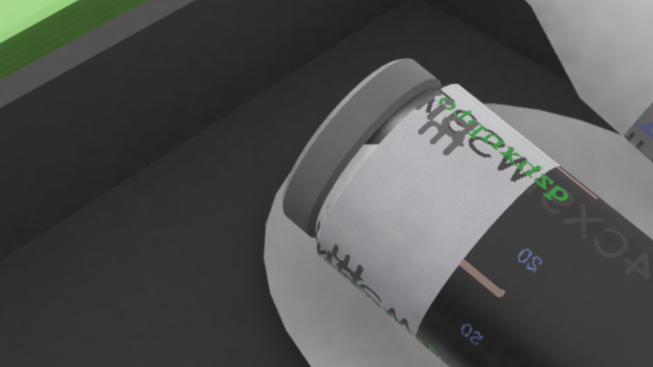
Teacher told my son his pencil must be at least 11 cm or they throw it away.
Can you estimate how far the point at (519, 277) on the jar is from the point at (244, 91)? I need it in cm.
21.4

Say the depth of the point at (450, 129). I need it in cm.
48.2

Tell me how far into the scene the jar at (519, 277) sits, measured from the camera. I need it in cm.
46.3

